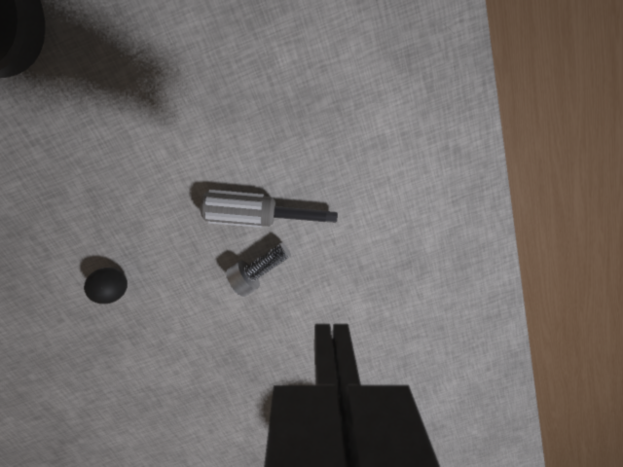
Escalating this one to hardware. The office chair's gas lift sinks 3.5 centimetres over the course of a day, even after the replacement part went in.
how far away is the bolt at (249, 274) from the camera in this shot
Around 27.8 centimetres

